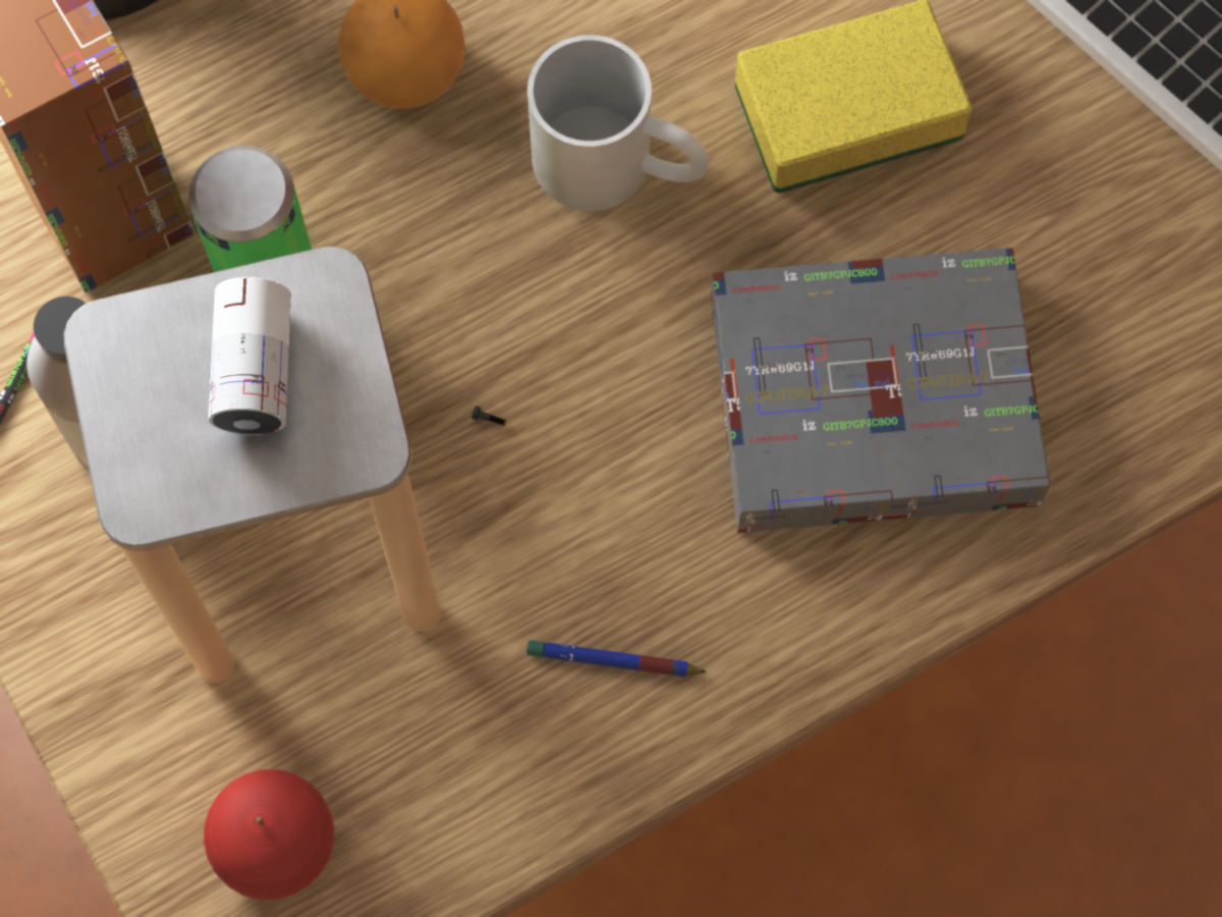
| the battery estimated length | 2.7 inches |
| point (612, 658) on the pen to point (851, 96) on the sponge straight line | 13.3 inches |
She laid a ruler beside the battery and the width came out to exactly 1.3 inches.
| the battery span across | 1.3 inches |
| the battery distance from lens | 44 inches |
